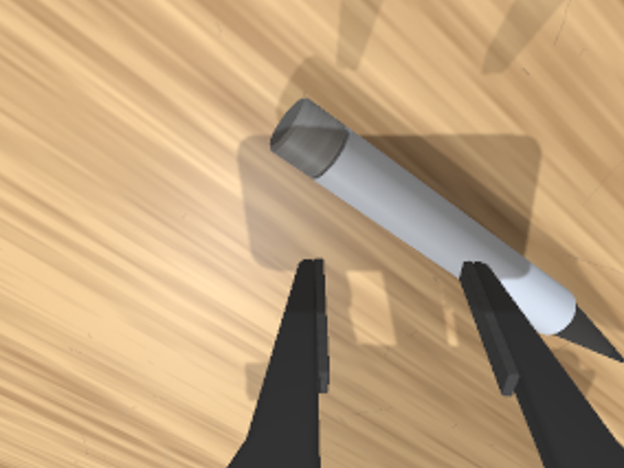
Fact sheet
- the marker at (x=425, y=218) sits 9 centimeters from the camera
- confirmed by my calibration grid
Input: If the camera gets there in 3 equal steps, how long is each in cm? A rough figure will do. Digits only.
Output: 3
